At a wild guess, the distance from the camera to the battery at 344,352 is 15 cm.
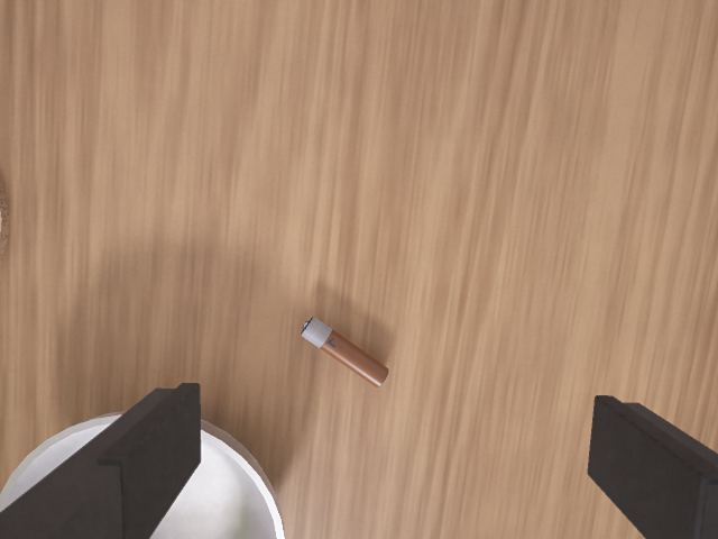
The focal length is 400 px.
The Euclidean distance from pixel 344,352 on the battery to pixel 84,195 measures 13.8 cm.
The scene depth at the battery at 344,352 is 18.3 cm.
